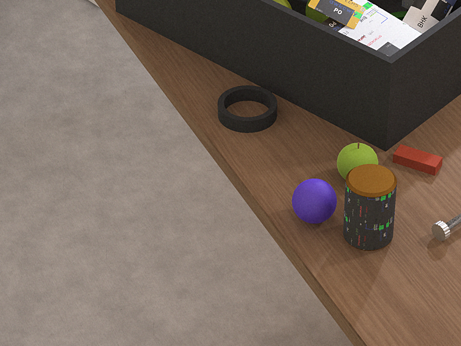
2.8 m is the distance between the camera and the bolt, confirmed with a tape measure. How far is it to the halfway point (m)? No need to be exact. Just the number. 1.4
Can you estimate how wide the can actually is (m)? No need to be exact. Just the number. 0.1
